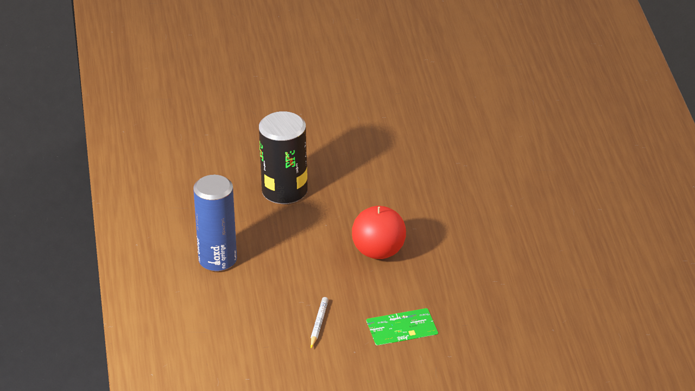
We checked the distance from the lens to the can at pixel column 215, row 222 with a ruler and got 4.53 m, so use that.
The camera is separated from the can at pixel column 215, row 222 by 4.53 m.
